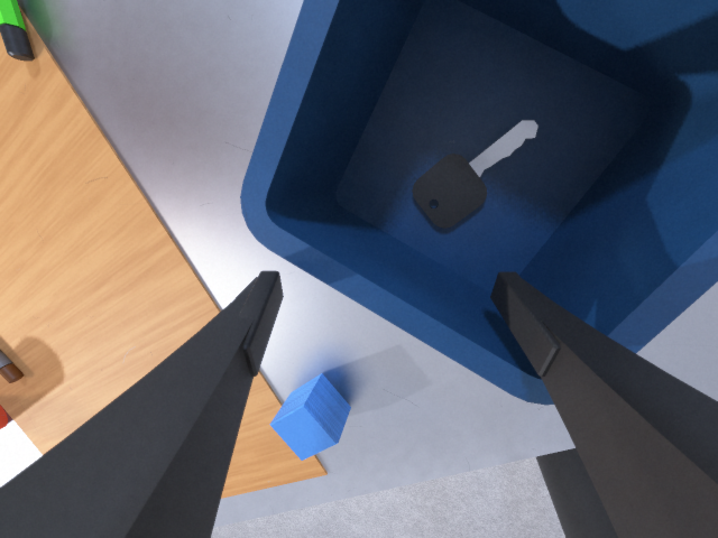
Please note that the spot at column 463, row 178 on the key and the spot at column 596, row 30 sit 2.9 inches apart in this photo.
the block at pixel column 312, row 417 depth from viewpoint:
7.9 inches
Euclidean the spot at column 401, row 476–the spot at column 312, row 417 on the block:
4.3 inches
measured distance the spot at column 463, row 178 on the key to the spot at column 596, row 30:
2.9 inches
